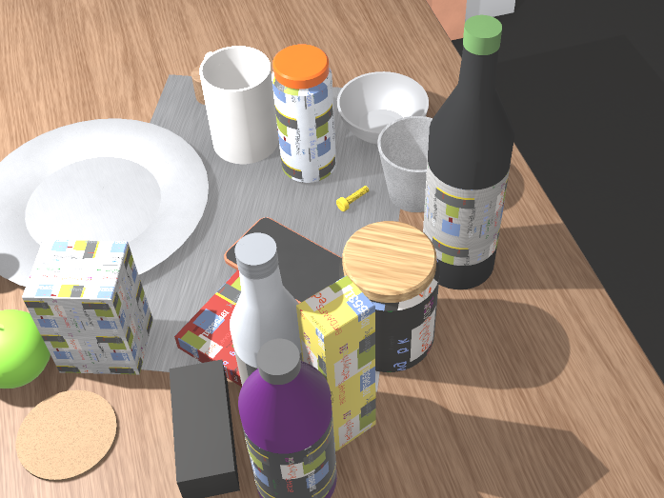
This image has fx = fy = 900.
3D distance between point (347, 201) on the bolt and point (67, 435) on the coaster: 0.36 meters
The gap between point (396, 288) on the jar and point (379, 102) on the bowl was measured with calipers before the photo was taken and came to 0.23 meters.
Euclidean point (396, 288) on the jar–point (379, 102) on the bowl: 0.23 meters
